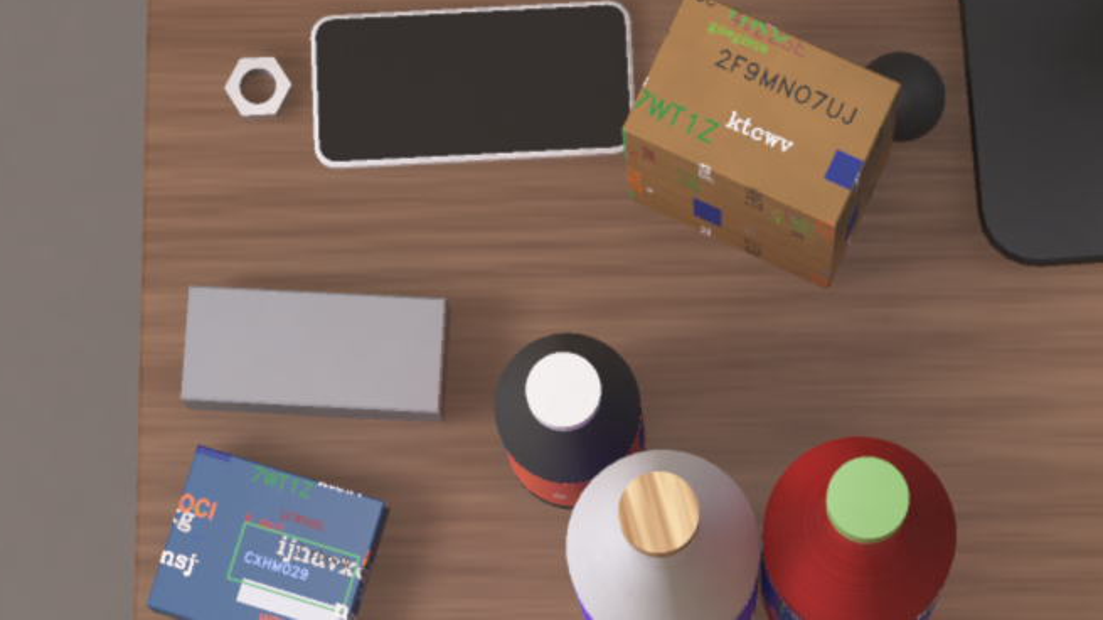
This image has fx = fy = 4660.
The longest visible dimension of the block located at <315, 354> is 0.11 metres.
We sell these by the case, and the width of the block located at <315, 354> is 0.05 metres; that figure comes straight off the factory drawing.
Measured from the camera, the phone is 1.92 metres away.
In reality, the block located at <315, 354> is 0.05 metres wide.
